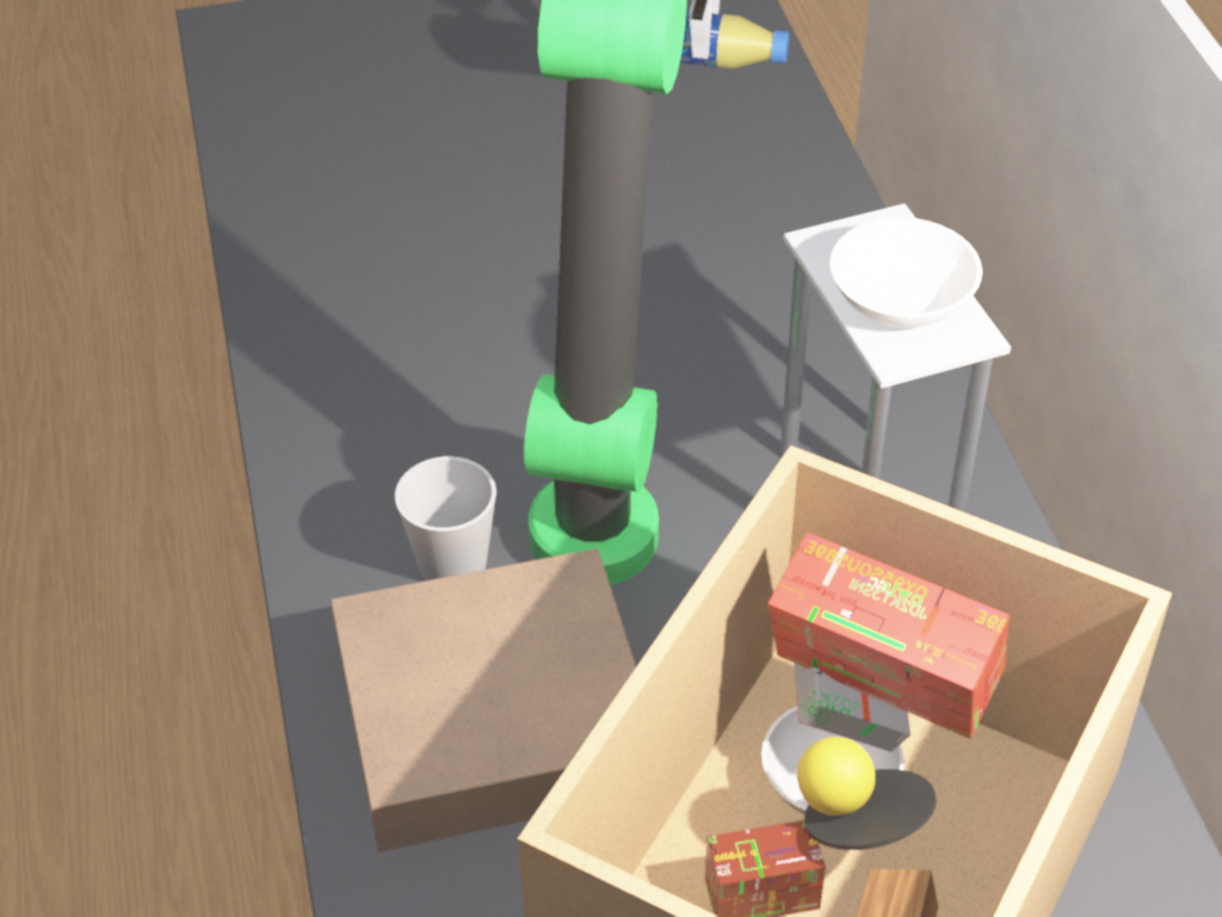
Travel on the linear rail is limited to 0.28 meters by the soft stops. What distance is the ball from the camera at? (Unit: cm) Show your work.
Physical size ≈ 5.5 cm
Edge pixels: (797, 776), (874, 776)
Size in the image = 874 - 797 = 77 px
Focal length ≈ 2010 px
Distance from the camera = focal length × physical size / size in the image = 2010 × 5.5 / 77 = 143.6 cm
